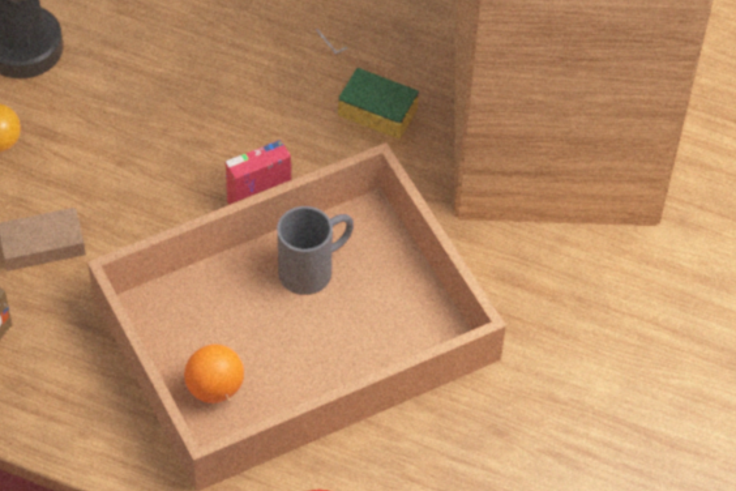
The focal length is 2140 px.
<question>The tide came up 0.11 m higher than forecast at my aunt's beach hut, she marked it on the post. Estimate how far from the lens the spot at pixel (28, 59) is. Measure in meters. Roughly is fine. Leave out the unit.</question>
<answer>2.8</answer>
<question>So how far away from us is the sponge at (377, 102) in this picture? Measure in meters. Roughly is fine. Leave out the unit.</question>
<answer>2.7</answer>
